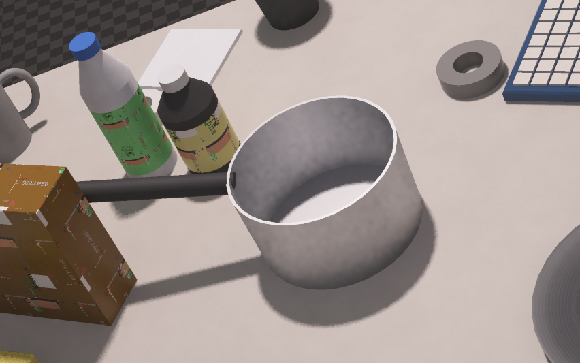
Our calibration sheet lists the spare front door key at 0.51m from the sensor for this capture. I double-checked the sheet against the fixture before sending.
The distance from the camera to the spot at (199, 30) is 1.73m.
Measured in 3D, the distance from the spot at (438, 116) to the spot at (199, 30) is 0.38m.
